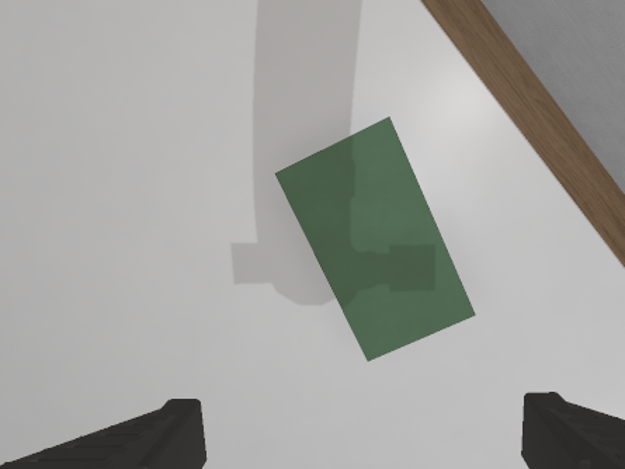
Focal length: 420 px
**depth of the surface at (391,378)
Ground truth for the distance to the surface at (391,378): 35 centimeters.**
35 centimeters.

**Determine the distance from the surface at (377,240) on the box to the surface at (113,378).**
26.9 centimeters.

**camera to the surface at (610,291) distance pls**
31.8 centimeters.

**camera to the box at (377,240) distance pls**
29.3 centimeters.

